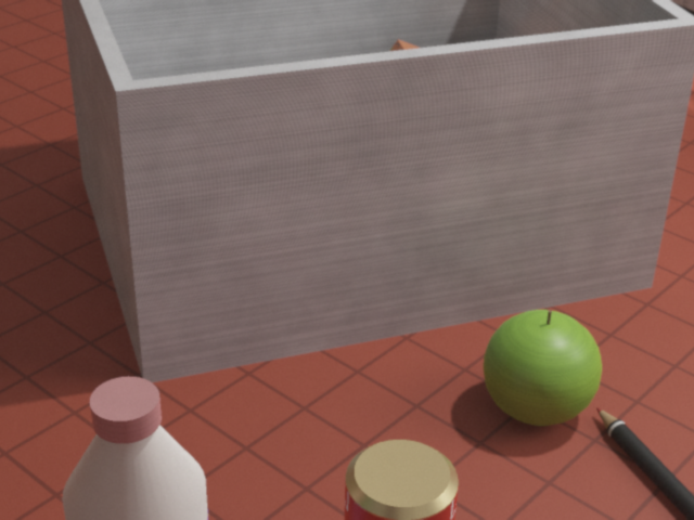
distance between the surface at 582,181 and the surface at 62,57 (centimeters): 65.4
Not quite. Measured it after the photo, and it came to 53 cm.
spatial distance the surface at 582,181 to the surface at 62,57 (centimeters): 53
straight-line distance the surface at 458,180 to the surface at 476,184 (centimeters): 1.2
